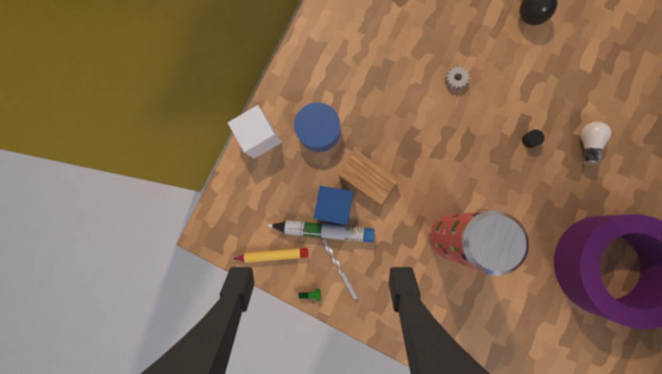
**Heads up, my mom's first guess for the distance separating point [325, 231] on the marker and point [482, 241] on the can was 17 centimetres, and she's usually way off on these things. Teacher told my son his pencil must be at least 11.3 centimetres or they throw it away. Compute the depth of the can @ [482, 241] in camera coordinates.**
About 28.5 centimetres

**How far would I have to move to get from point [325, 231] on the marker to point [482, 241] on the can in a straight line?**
About 18 centimetres

